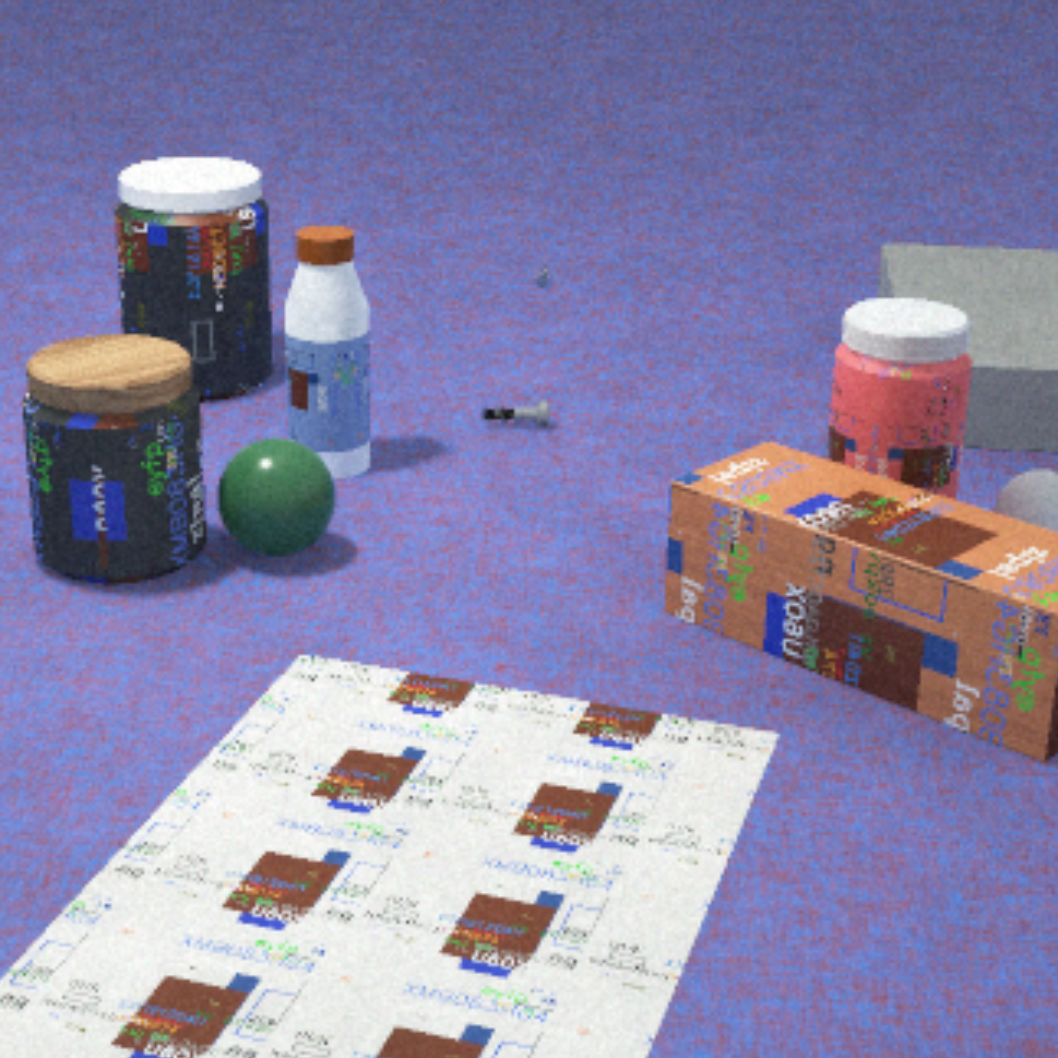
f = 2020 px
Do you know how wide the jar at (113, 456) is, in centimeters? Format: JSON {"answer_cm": 7.9}
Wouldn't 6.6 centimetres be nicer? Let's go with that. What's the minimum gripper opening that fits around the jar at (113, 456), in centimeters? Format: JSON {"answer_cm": 7.9}
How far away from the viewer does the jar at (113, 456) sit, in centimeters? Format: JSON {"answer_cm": 91.6}
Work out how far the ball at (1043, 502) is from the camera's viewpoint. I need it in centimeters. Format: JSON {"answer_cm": 95.8}
